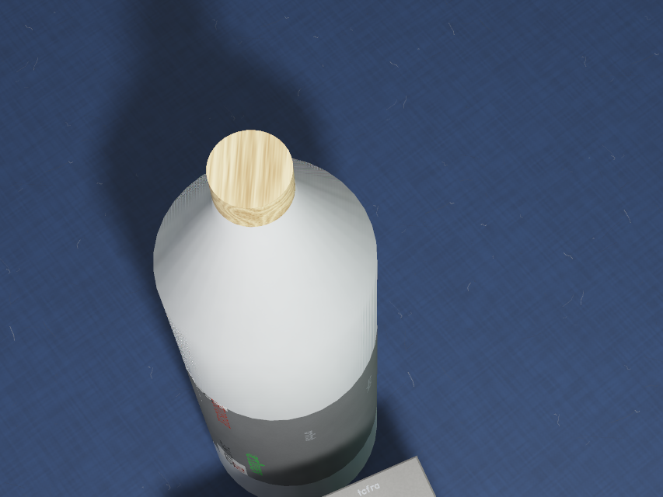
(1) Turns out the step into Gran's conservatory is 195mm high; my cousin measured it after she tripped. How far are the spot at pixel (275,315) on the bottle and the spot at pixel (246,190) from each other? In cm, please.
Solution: 6.3 cm
